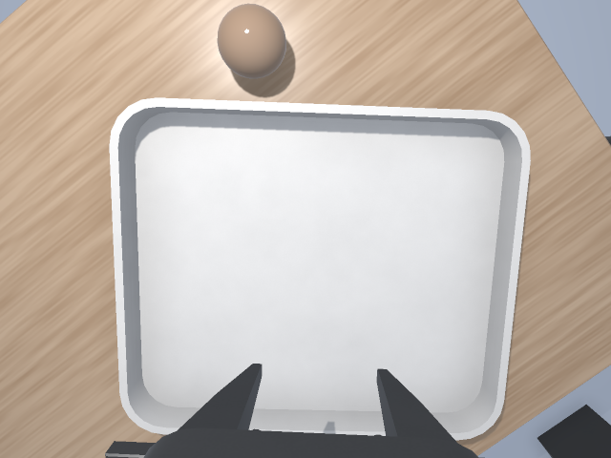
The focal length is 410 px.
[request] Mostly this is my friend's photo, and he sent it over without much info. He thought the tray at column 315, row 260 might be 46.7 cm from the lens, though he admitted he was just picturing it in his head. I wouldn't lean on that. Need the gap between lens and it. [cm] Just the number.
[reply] 33.4
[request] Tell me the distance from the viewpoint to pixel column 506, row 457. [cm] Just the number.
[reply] 139.7
